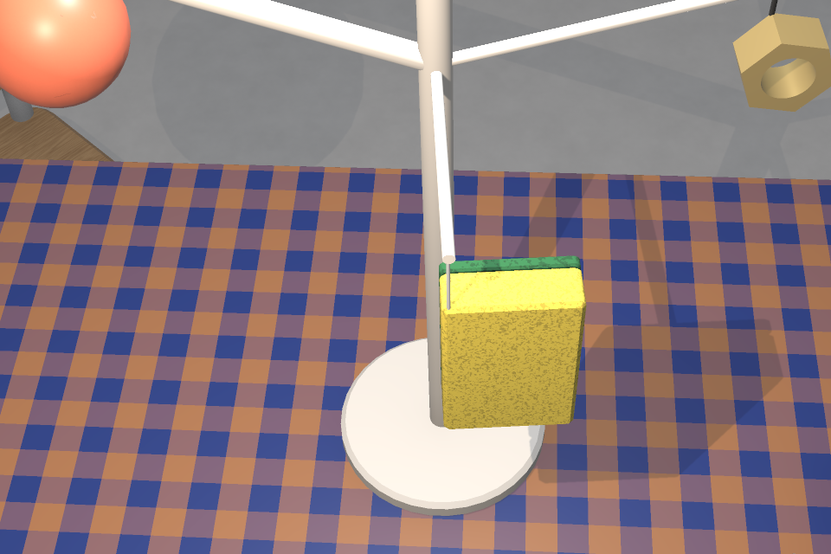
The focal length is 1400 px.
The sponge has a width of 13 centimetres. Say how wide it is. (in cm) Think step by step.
Actual size ≈ 13.0 cm, as given
There's nothing to calculate: the width is 13.0 cm.
